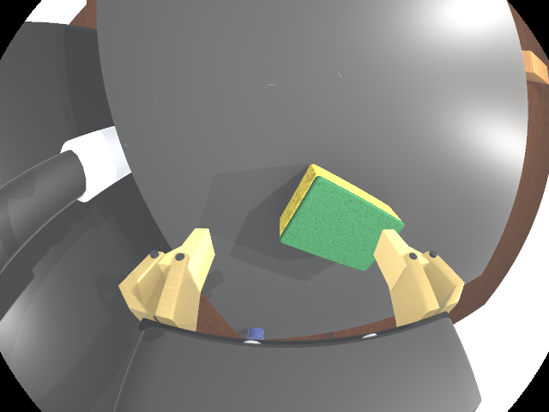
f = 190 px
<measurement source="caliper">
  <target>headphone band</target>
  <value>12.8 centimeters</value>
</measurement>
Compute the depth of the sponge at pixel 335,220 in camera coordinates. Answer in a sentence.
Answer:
The camera is 15.3 centimeters from the sponge at pixel 335,220.
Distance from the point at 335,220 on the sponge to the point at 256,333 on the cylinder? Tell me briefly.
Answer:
About 29 centimeters.
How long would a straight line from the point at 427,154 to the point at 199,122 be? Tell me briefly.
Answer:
Estimated: 23.1 centimeters.
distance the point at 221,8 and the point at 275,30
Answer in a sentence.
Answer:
It comes to 5.5 centimeters.
